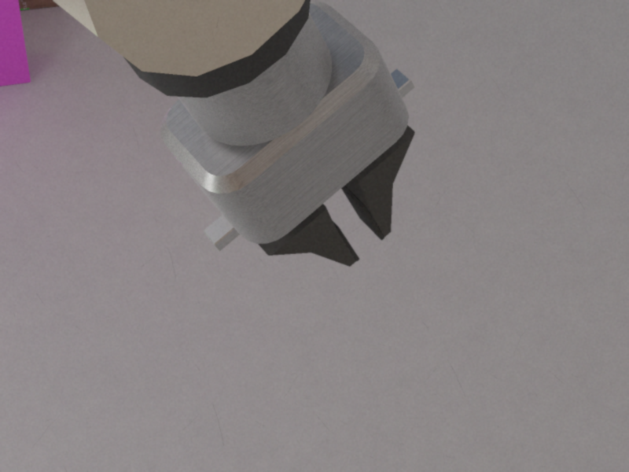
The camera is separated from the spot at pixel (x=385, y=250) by 199.6 centimetres.
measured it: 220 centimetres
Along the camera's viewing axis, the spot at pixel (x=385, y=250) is 220 centimetres out.
